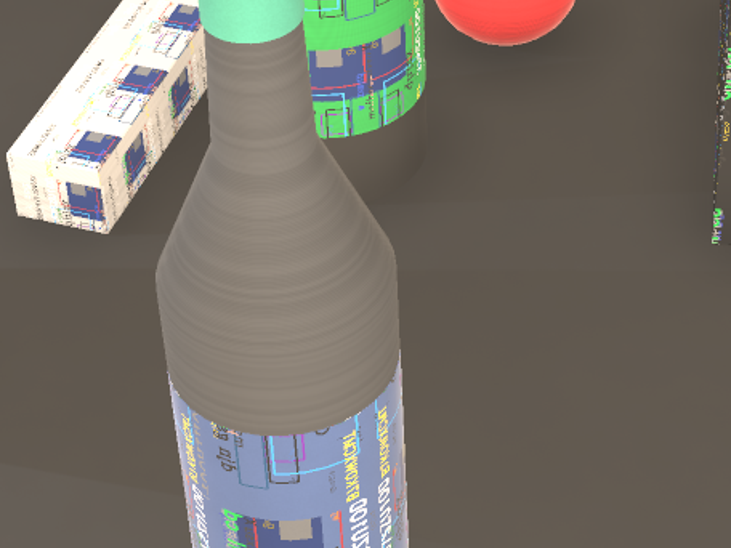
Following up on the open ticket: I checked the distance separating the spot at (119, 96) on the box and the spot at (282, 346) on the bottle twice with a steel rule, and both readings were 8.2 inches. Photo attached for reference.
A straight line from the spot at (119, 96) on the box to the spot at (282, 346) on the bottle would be 8.2 inches long.
